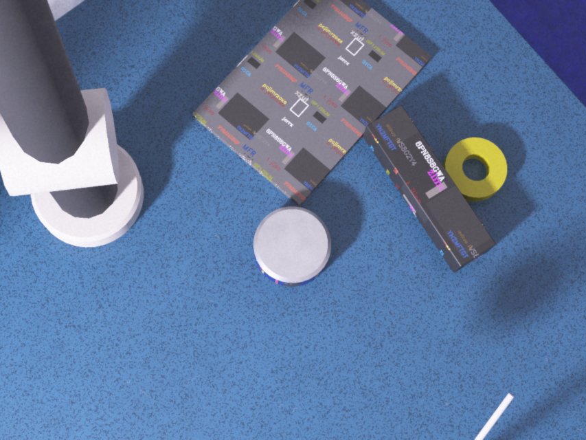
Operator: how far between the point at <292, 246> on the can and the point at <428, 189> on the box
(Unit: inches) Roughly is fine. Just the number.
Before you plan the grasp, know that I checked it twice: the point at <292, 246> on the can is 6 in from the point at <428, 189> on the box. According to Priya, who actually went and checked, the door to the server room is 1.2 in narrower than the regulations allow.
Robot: 6
